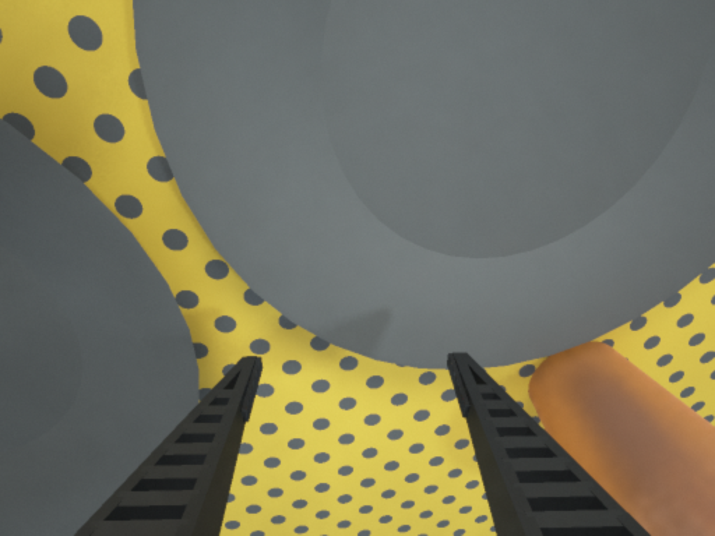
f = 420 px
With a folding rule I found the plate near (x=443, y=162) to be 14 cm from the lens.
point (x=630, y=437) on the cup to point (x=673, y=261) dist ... 7 cm.
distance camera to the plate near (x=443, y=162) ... 14 cm.
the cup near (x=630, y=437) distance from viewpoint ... 15 cm.
